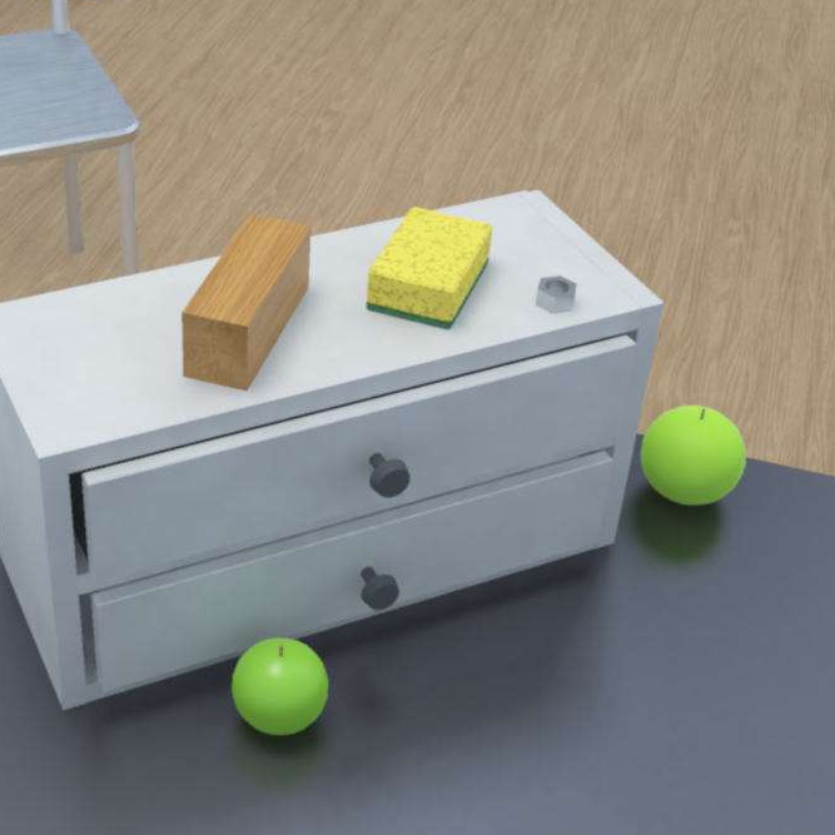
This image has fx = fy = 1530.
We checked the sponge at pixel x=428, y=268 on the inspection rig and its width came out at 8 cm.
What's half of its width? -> 4 cm
